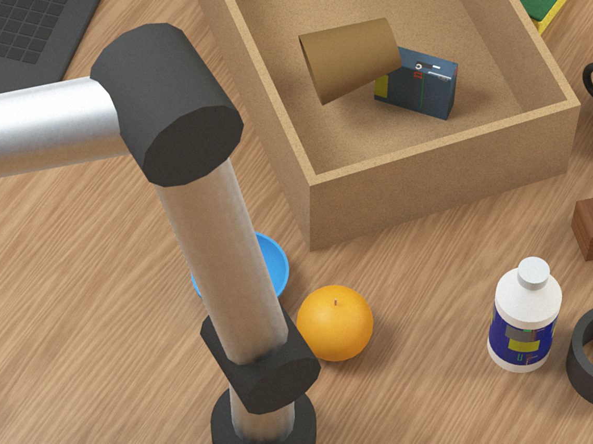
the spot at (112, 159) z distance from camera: 1.86 meters
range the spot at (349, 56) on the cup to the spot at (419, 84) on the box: 0.11 meters
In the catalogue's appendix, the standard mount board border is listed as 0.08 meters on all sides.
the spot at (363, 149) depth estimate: 1.86 meters
